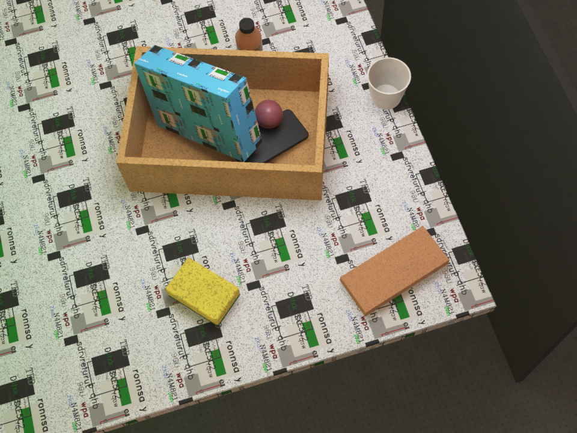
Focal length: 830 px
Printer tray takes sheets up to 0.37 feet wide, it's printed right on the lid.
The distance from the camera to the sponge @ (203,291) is 5 feet.
